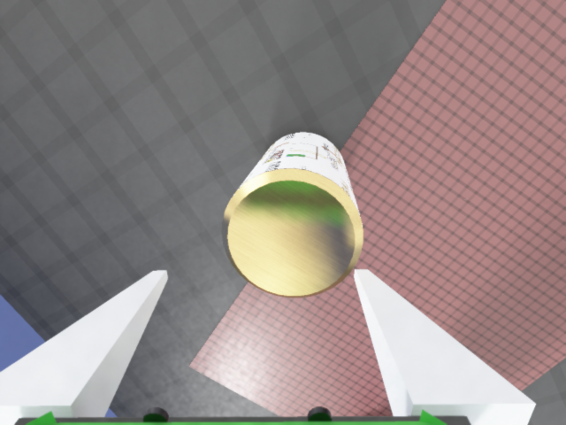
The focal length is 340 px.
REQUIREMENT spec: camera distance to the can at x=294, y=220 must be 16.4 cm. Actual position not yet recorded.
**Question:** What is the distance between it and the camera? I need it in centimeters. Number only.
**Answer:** 14.9

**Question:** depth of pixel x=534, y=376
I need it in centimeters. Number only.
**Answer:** 31.3

